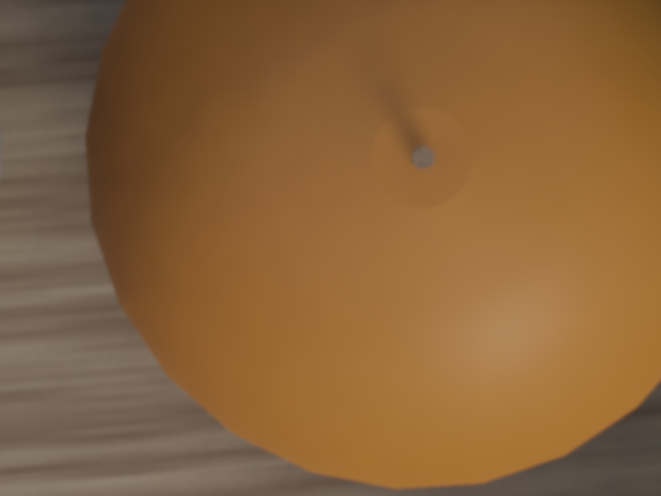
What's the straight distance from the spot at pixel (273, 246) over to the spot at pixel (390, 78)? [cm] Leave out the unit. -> 2.4
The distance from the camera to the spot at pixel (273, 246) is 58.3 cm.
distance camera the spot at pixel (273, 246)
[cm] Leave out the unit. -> 58.3
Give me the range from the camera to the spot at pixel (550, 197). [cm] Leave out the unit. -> 58.1
